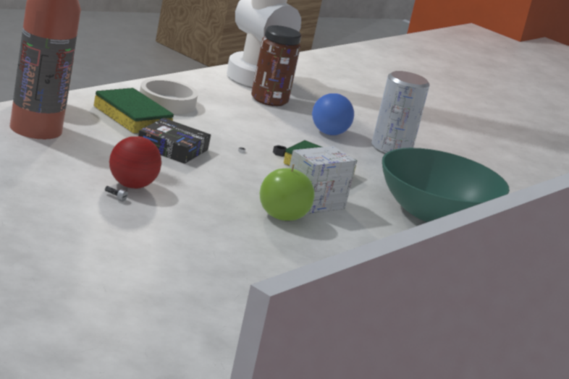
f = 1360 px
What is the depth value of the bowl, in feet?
6.6
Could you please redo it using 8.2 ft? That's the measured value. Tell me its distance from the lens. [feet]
8.2
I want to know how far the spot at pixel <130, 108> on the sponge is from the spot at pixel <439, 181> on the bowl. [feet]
1.9
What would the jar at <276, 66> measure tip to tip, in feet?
0.5
